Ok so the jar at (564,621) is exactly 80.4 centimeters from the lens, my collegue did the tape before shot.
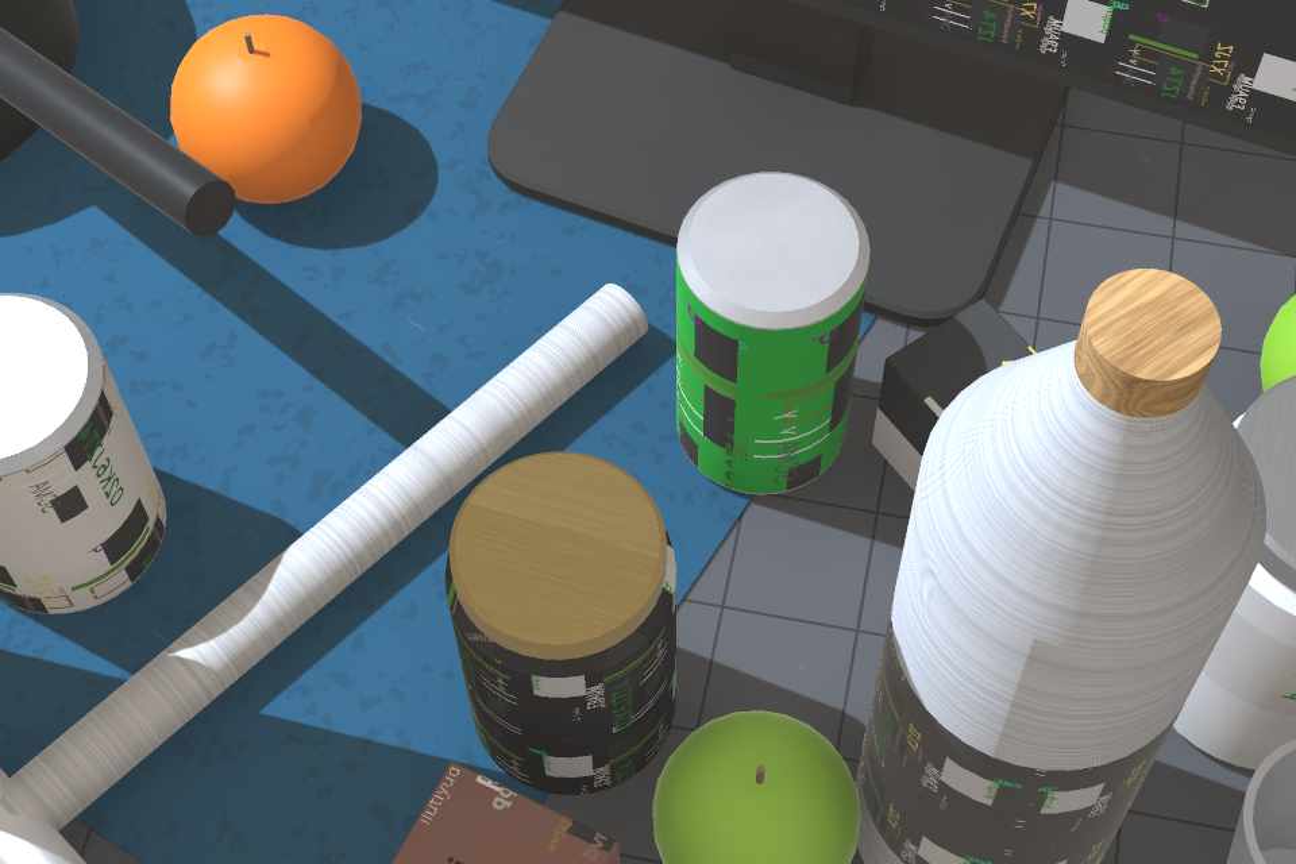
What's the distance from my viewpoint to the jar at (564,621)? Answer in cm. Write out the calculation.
Depth: about 80.4 cm (your figure)
So the depth is 80.4 cm.
